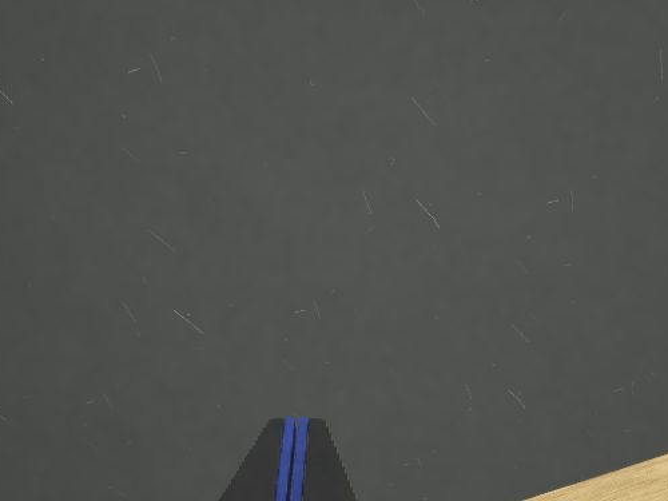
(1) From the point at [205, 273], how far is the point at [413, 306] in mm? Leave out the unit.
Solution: 145
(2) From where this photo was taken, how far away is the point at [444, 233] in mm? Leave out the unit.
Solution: 342
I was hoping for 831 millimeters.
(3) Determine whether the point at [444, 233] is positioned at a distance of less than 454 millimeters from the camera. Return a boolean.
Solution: True
